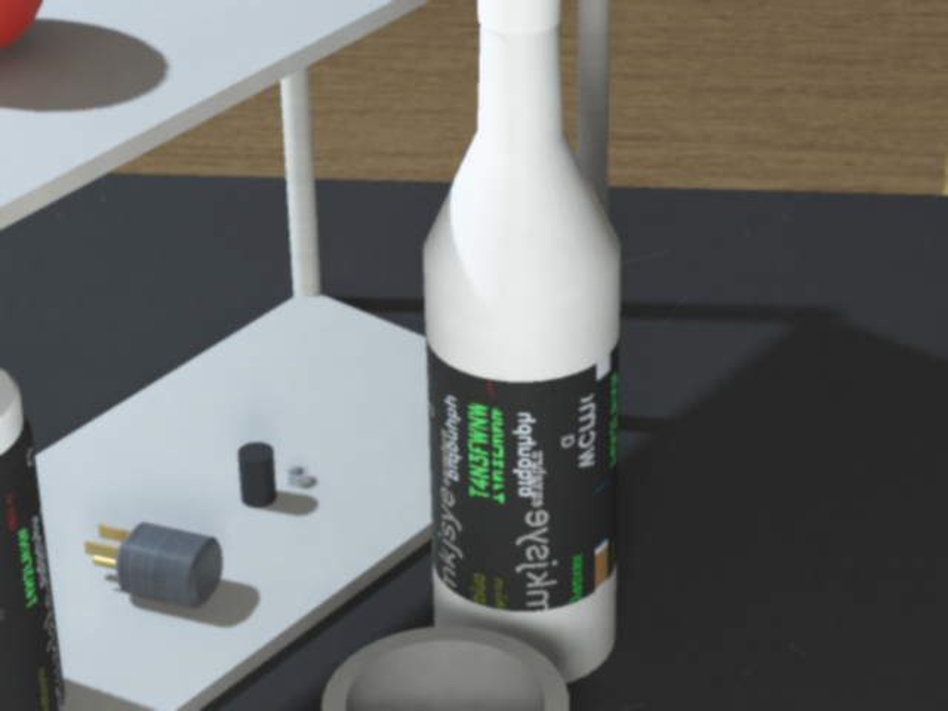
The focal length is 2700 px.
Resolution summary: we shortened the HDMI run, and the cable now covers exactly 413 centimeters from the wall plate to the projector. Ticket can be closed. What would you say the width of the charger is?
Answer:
About 3 centimeters.
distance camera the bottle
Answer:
About 102.5 centimeters.
